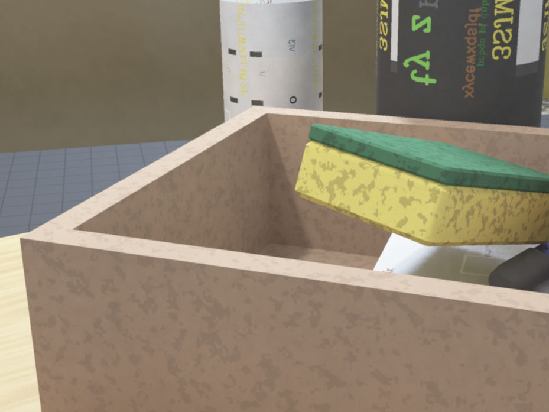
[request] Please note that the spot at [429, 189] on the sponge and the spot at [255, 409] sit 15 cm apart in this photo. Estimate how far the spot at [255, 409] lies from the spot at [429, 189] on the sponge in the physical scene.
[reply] 15 cm
